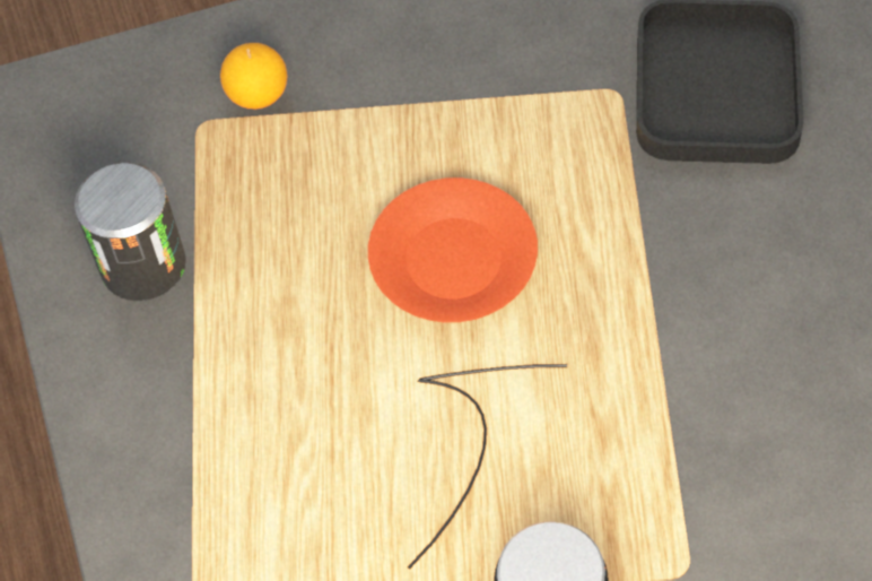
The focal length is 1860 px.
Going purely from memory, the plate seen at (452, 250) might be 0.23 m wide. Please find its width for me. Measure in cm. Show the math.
Depth ≈ 159.7 cm
Opposite edges: (368, 250), (537, 250)
Apparent size = 537 − 368 = 169 px
Actual size = depth × apparent size / focal length = 159.7 × 169 / 1860 = 14.5 cm
